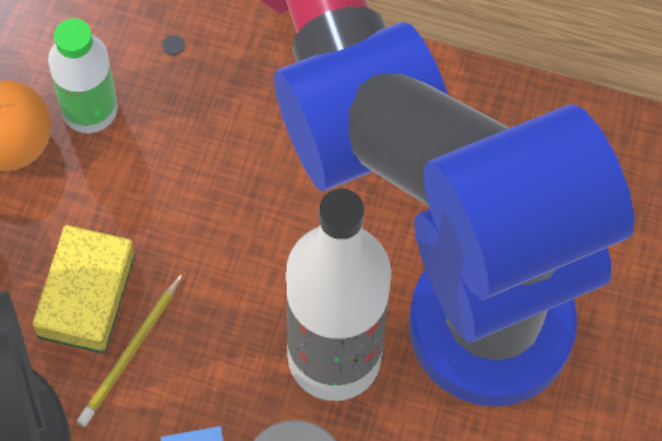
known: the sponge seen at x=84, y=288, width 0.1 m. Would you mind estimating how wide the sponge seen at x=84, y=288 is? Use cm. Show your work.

True size = 10.0 cm, as given
Answer: 10.0 cm
